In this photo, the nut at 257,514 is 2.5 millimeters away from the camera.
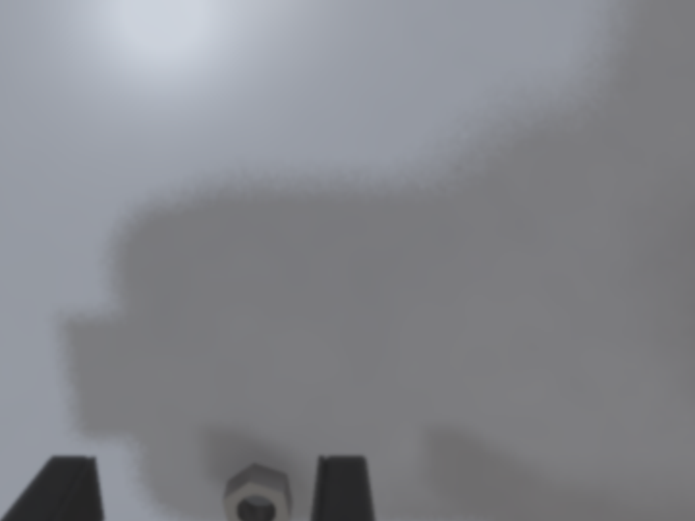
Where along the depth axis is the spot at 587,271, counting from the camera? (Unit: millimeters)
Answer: ~115 millimeters
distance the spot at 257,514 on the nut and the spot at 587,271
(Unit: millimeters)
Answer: ~64 millimeters
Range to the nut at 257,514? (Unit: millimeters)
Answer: I think there's been a mix-up: it looks like 131 millimeters, not 2.5 millimeters.
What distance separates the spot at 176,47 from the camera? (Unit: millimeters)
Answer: ~105 millimeters
